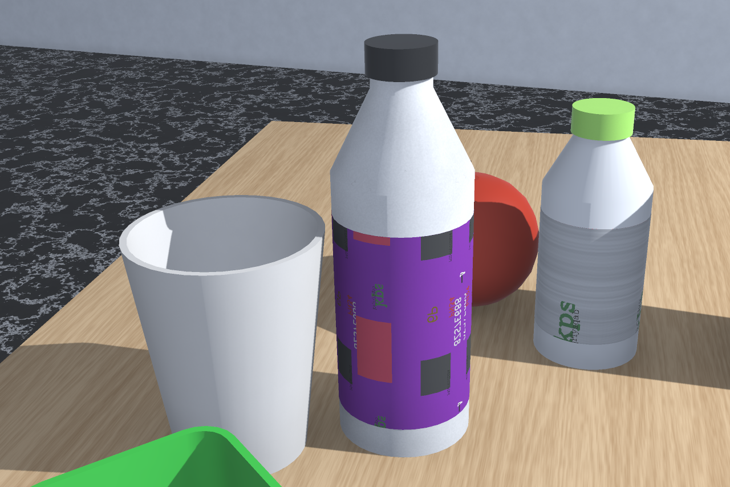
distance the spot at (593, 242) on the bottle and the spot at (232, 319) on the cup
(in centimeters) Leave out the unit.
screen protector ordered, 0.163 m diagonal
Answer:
19
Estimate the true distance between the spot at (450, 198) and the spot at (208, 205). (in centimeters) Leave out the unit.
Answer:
11.8
